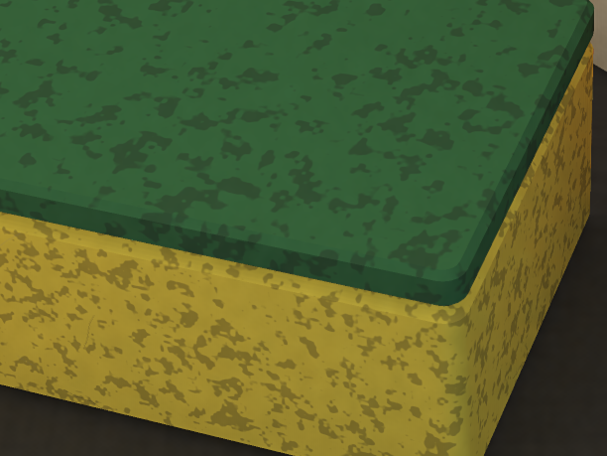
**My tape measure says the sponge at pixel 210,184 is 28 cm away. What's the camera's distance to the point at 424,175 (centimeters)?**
27.9 cm

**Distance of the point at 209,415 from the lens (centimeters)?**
29.7 cm

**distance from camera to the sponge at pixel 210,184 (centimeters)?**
28 cm

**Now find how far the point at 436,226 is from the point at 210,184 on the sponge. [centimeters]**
3 cm

